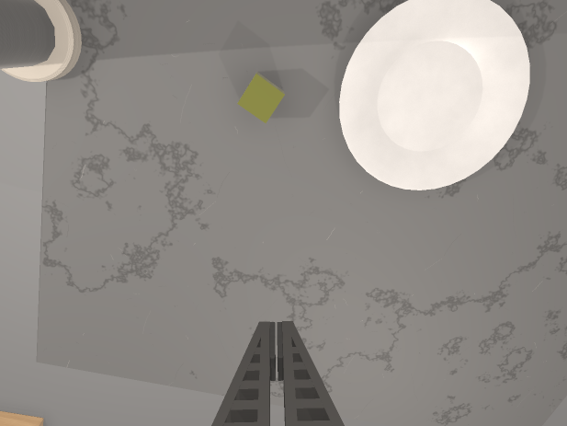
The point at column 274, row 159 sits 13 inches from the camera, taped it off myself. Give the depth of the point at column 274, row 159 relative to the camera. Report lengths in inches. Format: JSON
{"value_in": 13}
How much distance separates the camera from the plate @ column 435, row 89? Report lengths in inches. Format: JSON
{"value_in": 12}
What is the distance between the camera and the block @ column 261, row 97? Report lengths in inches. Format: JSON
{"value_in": 11}
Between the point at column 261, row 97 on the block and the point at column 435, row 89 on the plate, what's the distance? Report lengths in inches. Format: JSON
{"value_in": 6}
